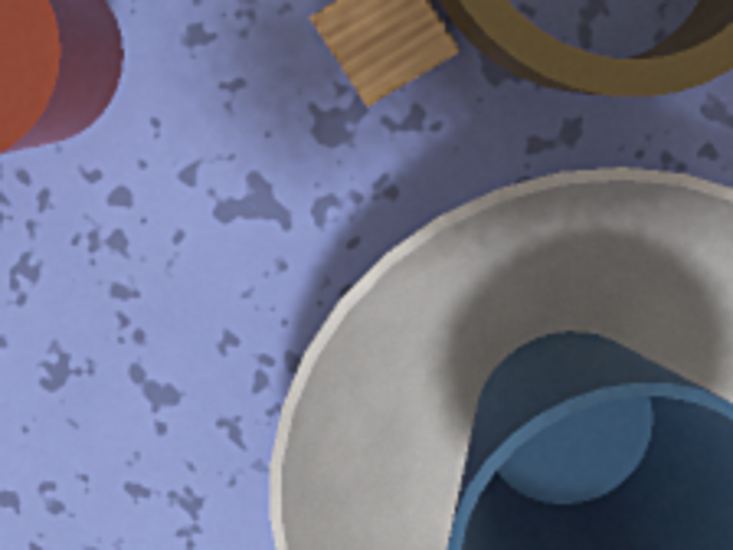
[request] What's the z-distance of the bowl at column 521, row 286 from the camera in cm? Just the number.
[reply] 25.6
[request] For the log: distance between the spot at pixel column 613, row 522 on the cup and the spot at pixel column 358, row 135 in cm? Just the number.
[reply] 13.5
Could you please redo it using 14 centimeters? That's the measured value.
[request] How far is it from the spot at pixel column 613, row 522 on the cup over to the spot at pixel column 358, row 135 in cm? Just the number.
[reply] 14
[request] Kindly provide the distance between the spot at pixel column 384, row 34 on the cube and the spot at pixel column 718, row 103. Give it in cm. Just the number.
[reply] 10.6
